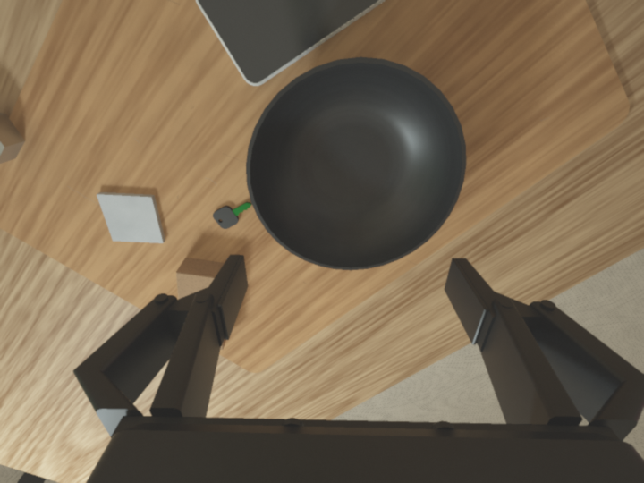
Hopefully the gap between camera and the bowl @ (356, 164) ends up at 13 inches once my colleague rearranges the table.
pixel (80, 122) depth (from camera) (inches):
10
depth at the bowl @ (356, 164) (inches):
11
